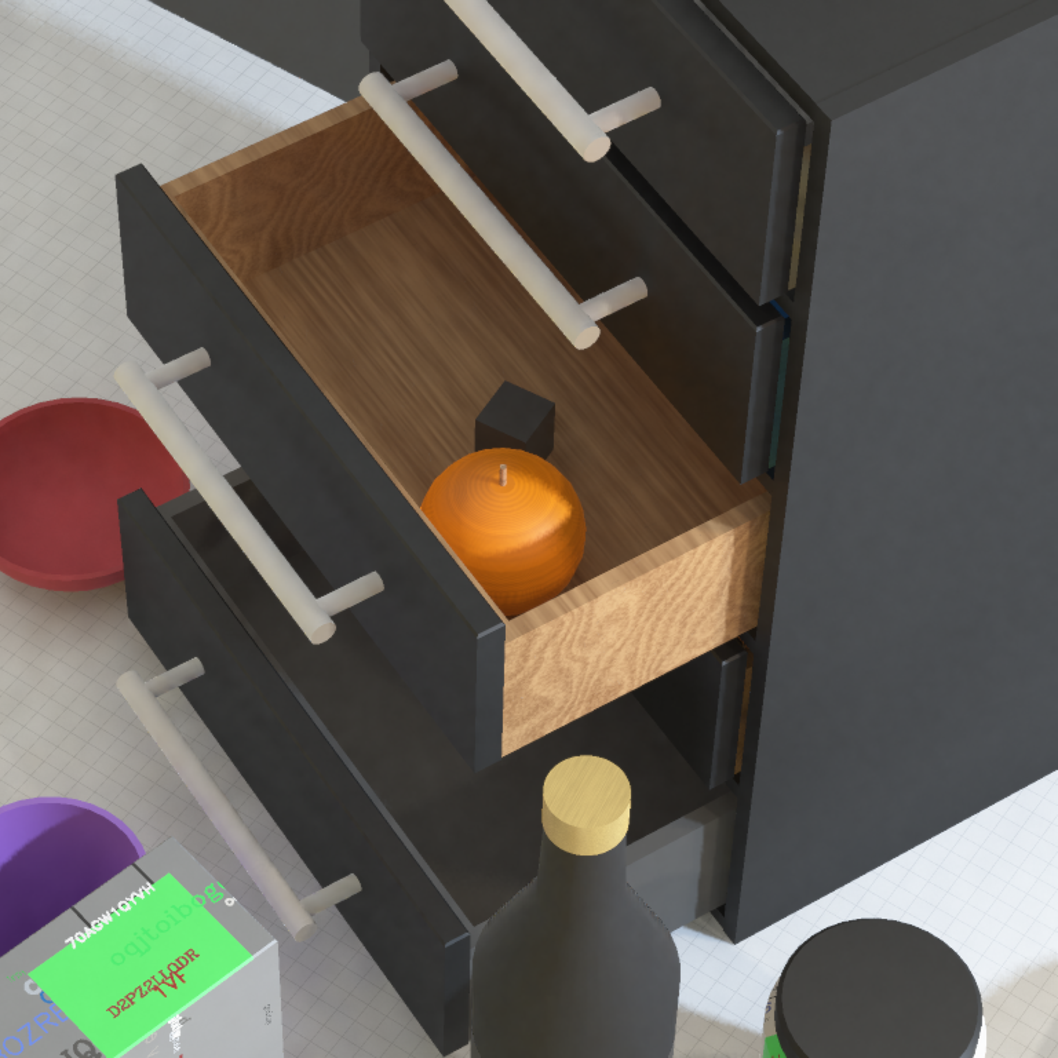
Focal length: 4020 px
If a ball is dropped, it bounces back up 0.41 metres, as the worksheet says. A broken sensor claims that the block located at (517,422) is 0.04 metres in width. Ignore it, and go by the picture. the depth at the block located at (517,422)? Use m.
1.56
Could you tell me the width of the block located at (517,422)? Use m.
0.03
